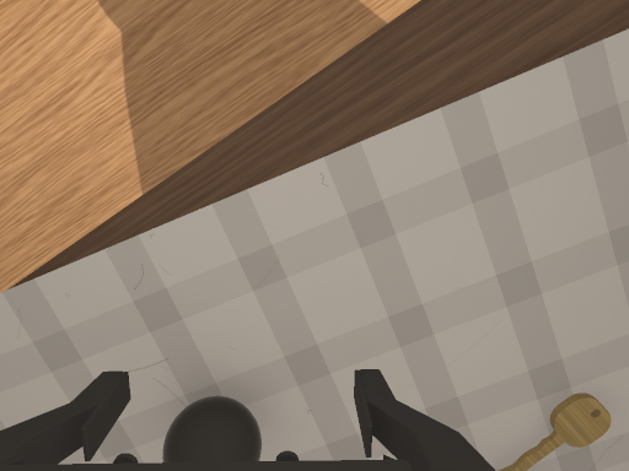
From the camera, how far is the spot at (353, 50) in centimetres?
15.1 centimeters.
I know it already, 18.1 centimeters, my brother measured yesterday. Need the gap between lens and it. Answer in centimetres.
That's 18.1 centimeters.
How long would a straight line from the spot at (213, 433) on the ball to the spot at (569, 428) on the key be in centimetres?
It comes to 17.3 centimeters.
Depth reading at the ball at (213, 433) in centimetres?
17.8 centimeters from the camera.
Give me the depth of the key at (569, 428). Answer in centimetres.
Depth: 21.5 centimeters.
